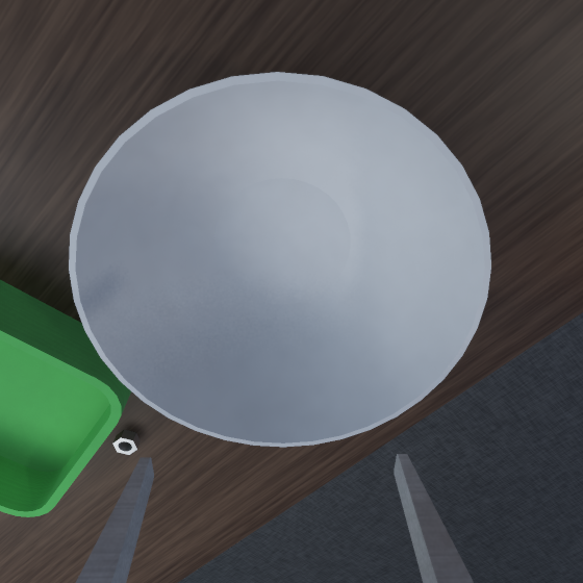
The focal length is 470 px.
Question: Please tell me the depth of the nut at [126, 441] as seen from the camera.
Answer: about 13.7 inches

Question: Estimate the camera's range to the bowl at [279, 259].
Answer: about 11.1 inches

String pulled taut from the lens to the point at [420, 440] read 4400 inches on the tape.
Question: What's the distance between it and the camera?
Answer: It looks closer to 58.7 inches, so I'd double-check that 4400 inches.

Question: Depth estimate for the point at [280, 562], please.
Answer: about 71.1 inches

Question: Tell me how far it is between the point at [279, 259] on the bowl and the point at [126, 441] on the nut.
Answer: about 7.4 inches

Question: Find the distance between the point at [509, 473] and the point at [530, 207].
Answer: about 61.9 inches

